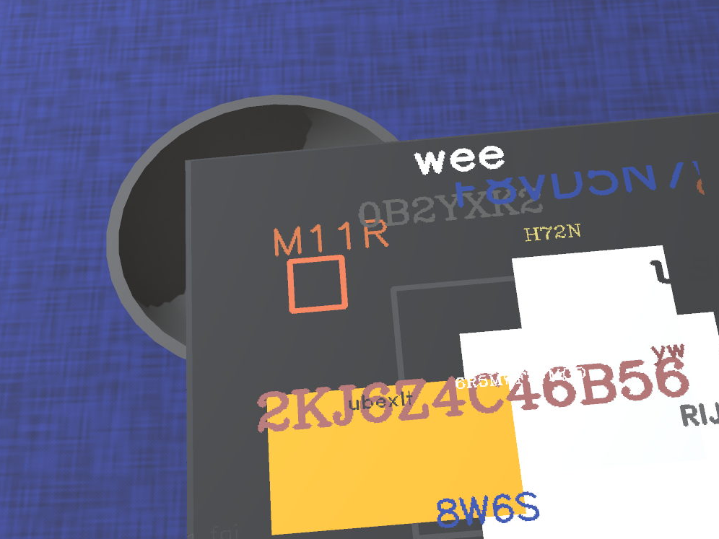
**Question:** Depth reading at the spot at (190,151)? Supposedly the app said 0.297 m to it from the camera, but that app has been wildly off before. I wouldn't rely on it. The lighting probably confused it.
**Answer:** About 0.352 m from the camera.

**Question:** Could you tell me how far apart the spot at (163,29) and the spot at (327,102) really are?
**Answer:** Close to 0.067 m.

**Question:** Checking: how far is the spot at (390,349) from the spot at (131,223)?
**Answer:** 0.196 m

